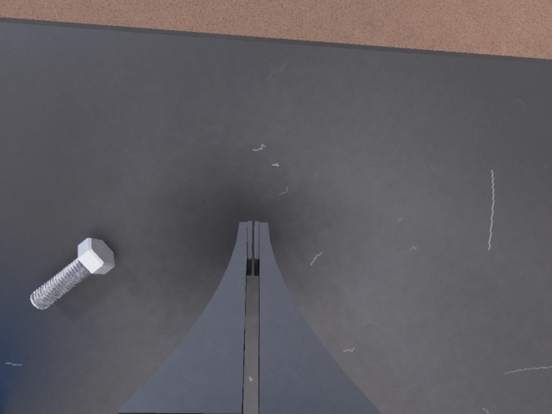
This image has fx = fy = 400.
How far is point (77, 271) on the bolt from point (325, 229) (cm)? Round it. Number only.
9
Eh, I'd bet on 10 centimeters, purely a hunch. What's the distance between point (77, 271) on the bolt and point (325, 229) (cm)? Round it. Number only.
9
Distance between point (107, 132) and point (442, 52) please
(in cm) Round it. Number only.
12
